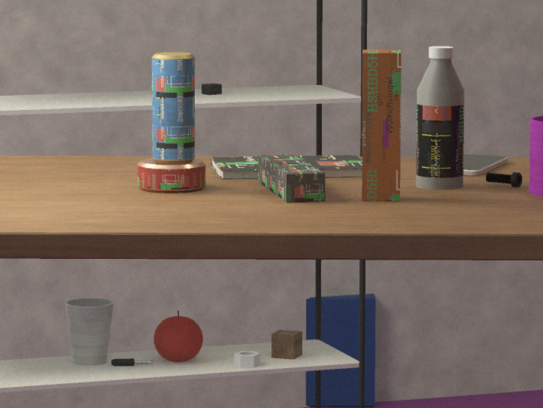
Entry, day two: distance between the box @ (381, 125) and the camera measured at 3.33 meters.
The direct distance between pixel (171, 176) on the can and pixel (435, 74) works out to 0.35 meters.
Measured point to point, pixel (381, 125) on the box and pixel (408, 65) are 3.02 meters apart.
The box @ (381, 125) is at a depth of 3.33 meters.
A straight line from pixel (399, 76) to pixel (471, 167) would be 0.31 meters long.
